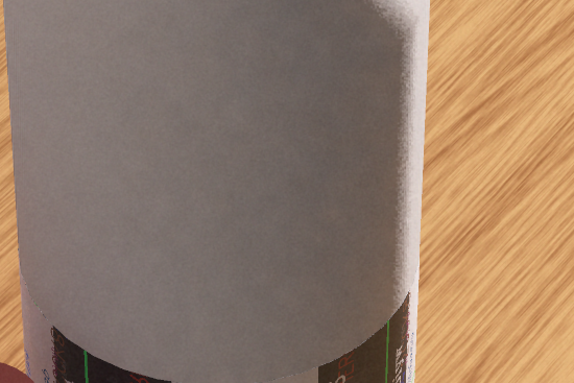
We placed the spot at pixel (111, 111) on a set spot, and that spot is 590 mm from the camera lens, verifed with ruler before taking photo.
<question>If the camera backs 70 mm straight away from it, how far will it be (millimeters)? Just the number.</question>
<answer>660</answer>
